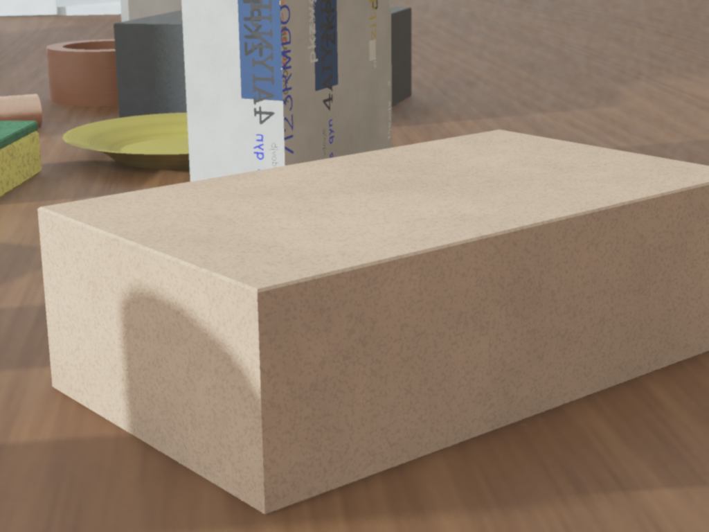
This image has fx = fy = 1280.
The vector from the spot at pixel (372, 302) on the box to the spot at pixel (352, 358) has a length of 18 millimeters.
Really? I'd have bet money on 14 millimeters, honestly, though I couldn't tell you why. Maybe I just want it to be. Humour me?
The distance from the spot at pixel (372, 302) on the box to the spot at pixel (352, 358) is 18 millimeters.
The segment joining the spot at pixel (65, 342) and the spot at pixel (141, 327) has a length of 59 millimeters.
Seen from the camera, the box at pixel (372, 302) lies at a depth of 381 millimeters.
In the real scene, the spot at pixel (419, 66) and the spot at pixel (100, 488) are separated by 1030 millimeters, point to point.
